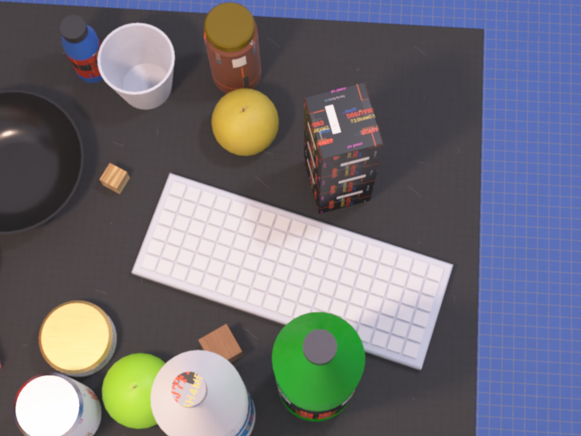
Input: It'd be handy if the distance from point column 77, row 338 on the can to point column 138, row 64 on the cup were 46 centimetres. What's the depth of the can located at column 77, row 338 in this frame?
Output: 118.2 centimetres.
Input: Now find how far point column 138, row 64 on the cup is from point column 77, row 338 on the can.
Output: 35.6 centimetres.
